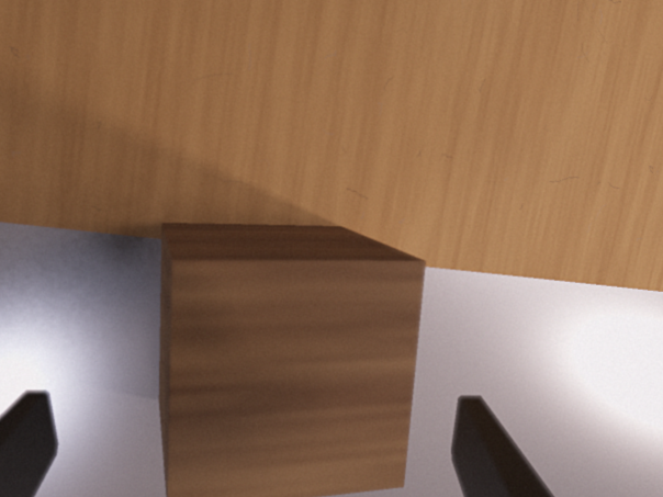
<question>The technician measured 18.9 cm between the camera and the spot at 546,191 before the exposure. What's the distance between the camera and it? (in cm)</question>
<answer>18.9 centimeters</answer>
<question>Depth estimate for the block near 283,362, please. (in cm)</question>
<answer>11.3 centimeters</answer>
